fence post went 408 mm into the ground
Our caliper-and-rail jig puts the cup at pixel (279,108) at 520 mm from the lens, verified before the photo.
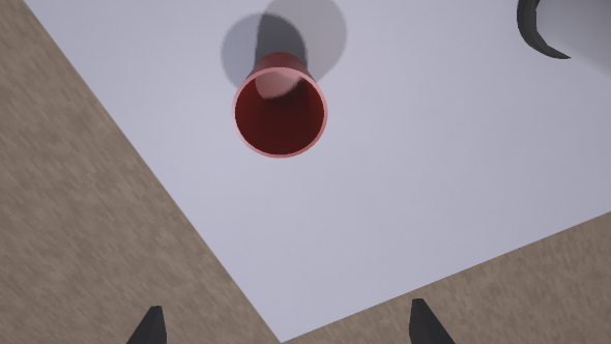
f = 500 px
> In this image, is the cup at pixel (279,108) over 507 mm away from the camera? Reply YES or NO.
YES.
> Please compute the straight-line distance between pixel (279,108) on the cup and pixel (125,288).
1393 mm.
